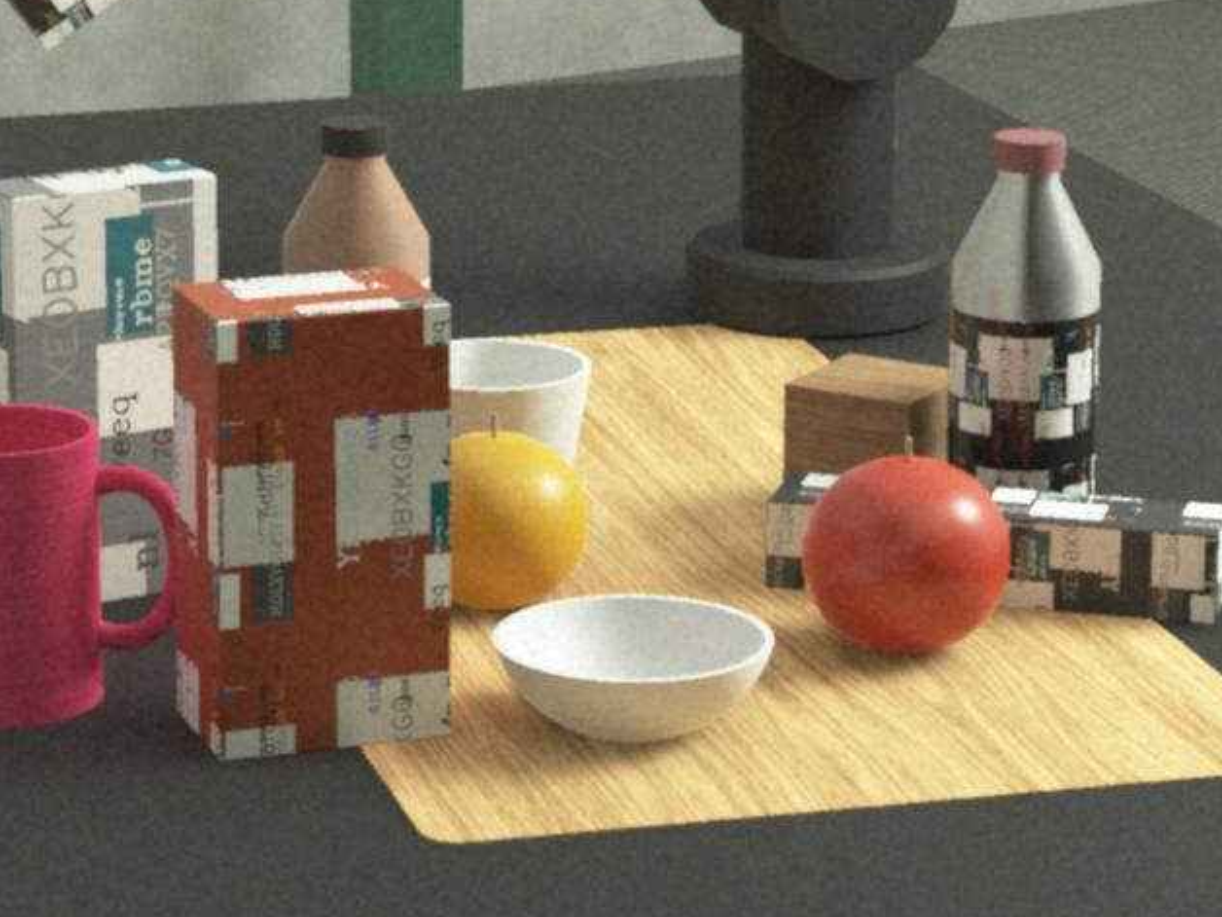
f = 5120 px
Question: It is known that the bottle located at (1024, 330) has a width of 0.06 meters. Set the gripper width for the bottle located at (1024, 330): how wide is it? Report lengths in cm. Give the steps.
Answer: Actual size = 6.0 cm (from the question)
There's nothing to calculate: the width is 6.0 cm.
